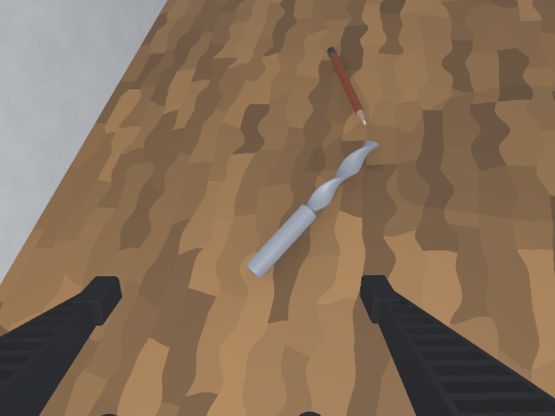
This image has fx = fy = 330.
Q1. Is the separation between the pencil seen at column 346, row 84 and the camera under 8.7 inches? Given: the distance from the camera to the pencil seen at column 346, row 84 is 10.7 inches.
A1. Nope

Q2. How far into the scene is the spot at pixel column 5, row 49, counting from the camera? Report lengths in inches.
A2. 19.8 inches

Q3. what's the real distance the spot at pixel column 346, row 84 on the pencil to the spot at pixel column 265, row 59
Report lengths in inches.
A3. 3.6 inches

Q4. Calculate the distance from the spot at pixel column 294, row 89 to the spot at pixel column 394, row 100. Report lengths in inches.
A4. 3.3 inches

